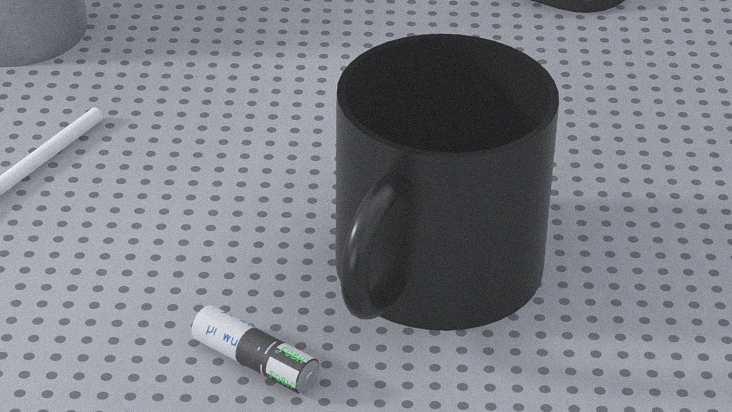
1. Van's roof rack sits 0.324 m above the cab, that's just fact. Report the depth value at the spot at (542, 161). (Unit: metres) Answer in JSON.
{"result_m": 0.692}
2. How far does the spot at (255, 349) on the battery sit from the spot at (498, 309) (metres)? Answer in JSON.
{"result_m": 0.097}
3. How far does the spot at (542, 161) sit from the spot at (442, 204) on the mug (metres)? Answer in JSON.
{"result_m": 0.042}
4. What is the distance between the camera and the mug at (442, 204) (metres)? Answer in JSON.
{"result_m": 0.68}
